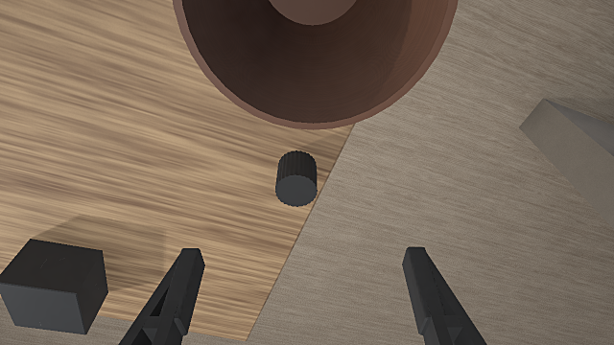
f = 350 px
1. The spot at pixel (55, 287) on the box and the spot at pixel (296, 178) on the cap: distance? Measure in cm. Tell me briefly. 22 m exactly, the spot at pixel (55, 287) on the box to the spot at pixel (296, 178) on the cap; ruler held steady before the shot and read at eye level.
Roughly 22.5 cm. The 22 m figure must have the wrong number or unit.
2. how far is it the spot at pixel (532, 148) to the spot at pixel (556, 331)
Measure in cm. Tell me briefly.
approx 140.6 cm
